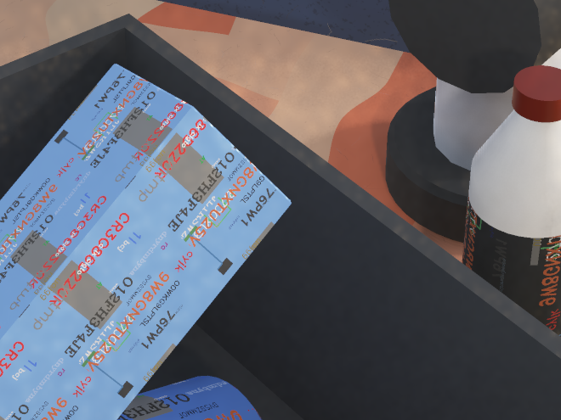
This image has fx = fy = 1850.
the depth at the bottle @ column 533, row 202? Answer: I'd estimate 910 millimeters.
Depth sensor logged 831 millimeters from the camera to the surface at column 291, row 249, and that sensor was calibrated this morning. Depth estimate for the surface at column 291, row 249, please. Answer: It's 831 millimeters away.
